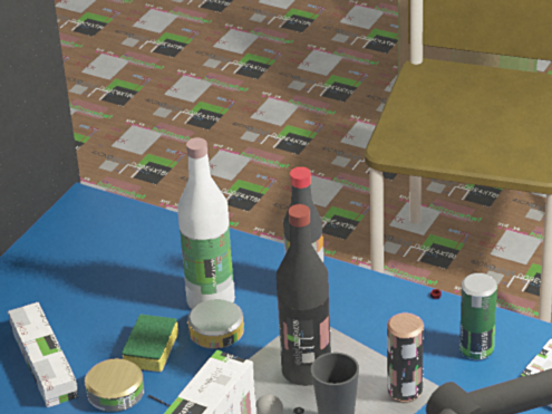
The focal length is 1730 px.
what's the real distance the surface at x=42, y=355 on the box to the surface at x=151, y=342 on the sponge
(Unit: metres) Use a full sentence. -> Measured in 3D, the distance from the surface at x=42, y=355 on the box to the surface at x=151, y=342 on the sponge is 0.16 meters.
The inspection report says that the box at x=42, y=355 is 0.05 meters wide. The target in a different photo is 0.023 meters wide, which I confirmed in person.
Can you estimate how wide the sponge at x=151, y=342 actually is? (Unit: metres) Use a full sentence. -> The width across the sponge at x=151, y=342 works out to 0.07 meters.
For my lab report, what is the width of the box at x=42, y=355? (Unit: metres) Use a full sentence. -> For the box at x=42, y=355, the width is 0.05 meters.
